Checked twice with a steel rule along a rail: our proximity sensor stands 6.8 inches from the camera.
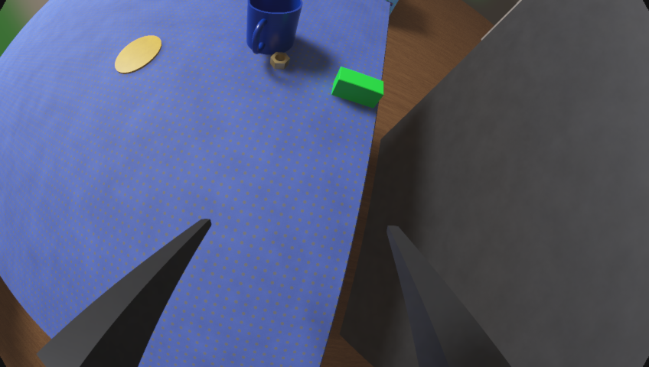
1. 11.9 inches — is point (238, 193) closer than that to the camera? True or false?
True
